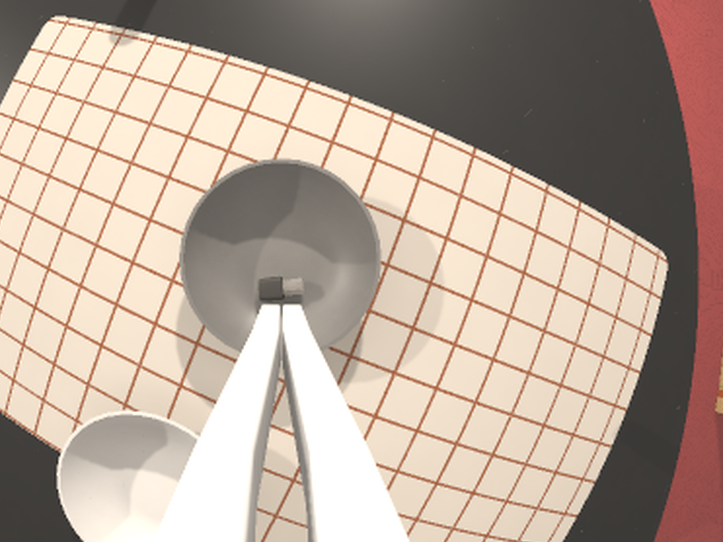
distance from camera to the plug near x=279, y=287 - 30.9 cm
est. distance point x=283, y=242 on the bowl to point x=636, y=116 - 38.8 cm
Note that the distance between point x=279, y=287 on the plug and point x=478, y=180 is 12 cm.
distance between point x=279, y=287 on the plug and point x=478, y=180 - 12 cm
